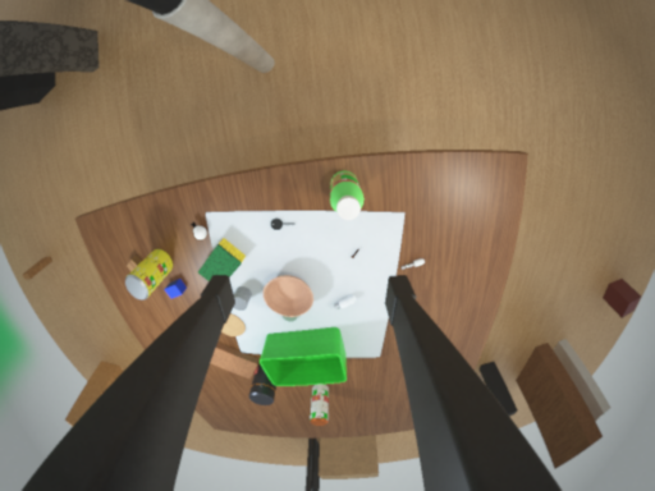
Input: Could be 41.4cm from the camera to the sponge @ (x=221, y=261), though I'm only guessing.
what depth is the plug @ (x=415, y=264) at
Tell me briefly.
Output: Roughly 52.5cm.
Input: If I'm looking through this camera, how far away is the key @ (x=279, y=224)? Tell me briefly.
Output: Maybe 49.9cm.
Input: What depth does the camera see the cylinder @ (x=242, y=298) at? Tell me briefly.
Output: 54cm.
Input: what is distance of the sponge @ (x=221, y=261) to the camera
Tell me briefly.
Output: Estimated at 50.4cm.
